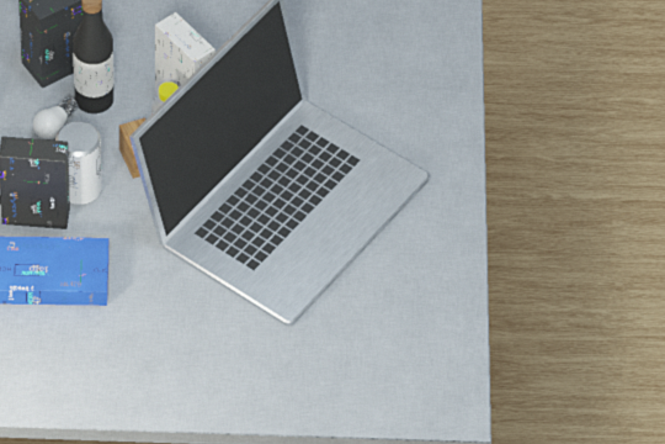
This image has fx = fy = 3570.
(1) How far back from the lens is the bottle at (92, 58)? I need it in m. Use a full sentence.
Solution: The camera sees the bottle at (92, 58) at a depth of 5.31 metres.
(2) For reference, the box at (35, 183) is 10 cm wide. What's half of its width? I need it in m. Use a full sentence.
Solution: Going by the figure you gave, it's 0.05 metres.
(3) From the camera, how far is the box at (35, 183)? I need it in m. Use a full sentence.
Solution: Measured from the camera, the box at (35, 183) is 5.2 metres away.
